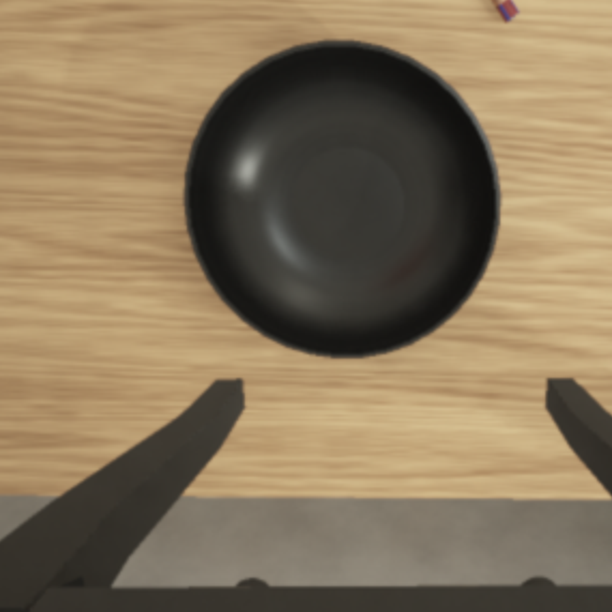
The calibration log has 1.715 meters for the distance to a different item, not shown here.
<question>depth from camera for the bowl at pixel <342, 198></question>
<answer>Around 0.344 meters.</answer>
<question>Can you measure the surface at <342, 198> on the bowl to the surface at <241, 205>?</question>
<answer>I get 0.068 meters.</answer>
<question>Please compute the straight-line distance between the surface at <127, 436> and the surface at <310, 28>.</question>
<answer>About 0.331 meters.</answer>
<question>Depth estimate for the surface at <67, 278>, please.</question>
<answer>Somewhere near 0.395 meters.</answer>
